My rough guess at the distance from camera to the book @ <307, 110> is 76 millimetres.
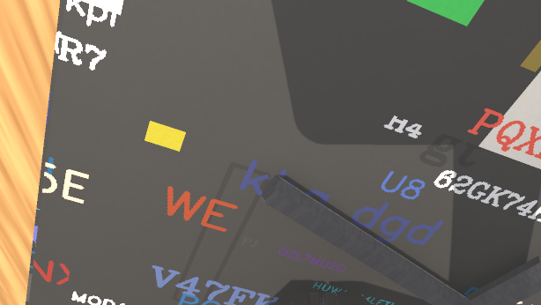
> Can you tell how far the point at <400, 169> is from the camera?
about 82 millimetres
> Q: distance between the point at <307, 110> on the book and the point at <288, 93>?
about 4 millimetres
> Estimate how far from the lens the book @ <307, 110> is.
about 75 millimetres
